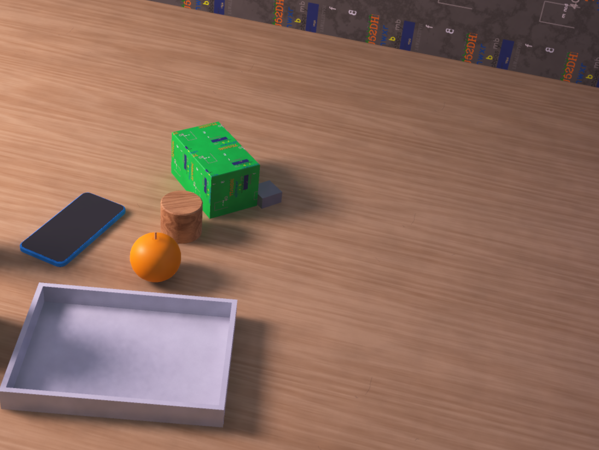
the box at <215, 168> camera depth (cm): 127
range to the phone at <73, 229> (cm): 123.9
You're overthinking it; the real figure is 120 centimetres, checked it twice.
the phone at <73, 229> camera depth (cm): 120
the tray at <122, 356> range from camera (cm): 104.4
